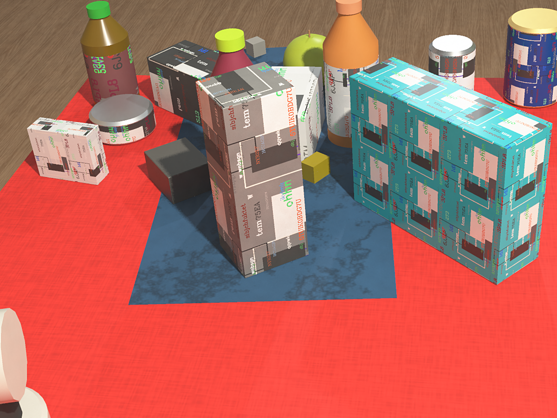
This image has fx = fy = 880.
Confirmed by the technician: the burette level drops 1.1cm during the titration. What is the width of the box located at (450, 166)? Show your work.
Depth ~ 90.0 cm
Edges: (351, 132), (542, 211)
Apparent size = sqrt((542 - 351)**2 + (211 - 132)**2) = 207 px
True size = depth * apparent size / focal length = 90.0 * 207 / 880 = 21.2 cm
